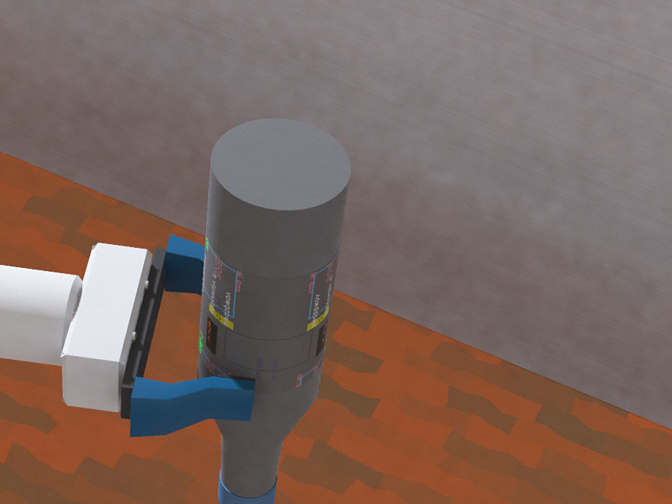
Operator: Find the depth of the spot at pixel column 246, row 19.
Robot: 1125 millimetres
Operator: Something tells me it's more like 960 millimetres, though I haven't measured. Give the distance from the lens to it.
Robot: 1125 millimetres
